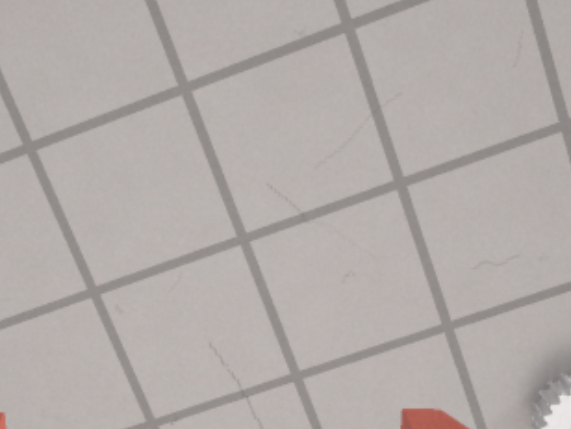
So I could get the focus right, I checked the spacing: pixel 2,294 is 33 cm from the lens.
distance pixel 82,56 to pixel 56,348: 12 cm
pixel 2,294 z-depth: 33 cm
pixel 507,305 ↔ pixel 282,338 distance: 9 cm
